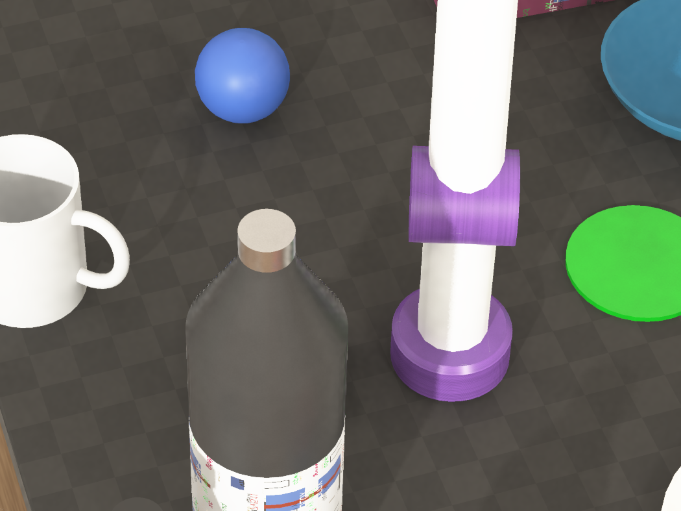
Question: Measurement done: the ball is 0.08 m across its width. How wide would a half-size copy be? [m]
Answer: 0.04 m

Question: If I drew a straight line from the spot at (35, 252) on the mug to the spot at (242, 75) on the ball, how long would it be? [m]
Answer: 0.27 m

